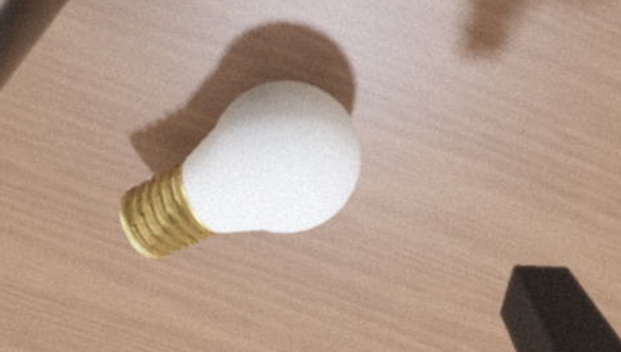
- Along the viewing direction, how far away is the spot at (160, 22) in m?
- 0.13 meters, roughly.
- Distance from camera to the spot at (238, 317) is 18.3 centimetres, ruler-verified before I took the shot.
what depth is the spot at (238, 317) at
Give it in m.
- I'll go with the given 0.183 meters.
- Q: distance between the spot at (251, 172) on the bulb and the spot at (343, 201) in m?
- It comes to 0.02 meters.
